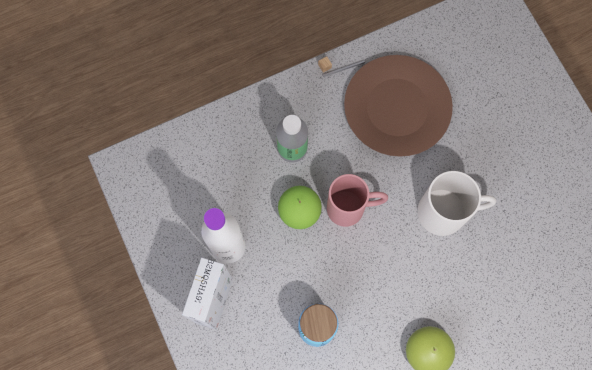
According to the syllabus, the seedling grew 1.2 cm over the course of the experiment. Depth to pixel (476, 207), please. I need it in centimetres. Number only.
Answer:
121.8
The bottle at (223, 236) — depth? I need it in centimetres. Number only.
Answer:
114.5
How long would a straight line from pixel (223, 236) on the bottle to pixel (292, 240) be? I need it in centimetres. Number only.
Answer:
20.5
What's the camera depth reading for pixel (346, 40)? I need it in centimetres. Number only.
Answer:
231.1
